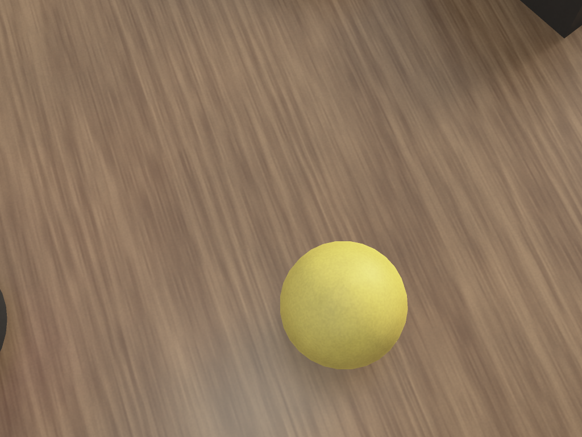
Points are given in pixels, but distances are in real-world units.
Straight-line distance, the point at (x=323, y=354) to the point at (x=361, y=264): 2.9 cm.
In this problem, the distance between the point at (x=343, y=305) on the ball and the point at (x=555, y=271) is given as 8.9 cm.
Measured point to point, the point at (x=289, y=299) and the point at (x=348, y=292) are 1.9 cm apart.
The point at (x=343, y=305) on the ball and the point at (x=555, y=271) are 8.9 cm apart.
